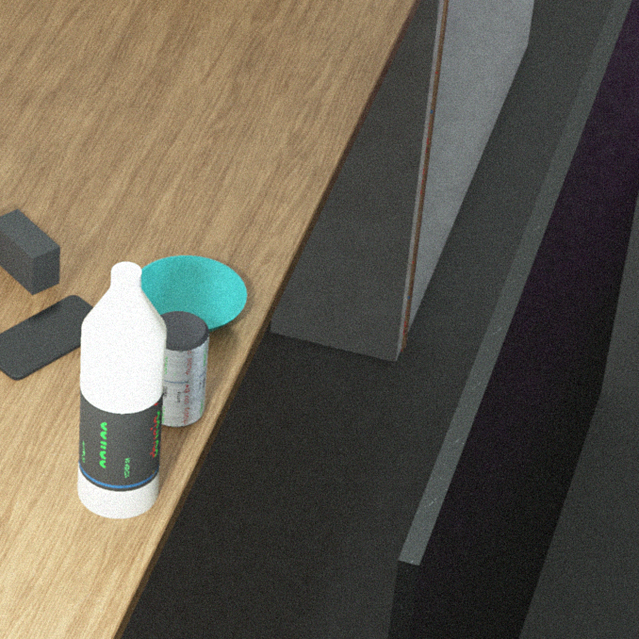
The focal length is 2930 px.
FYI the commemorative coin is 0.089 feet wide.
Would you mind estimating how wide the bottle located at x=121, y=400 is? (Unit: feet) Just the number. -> 0.3
